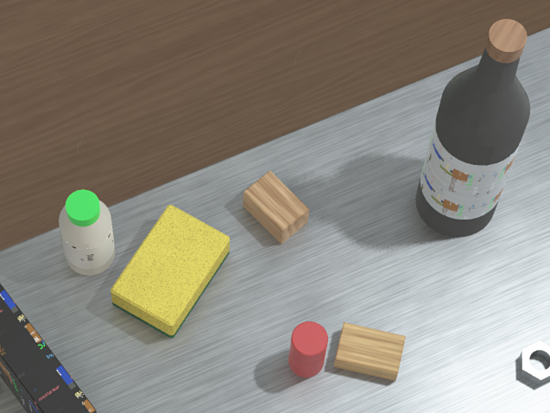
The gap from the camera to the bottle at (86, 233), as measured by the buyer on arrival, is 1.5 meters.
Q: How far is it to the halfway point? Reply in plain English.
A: It works out to 0.75 meters.
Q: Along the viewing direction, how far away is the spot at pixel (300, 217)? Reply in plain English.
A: 1.57 meters from the camera.
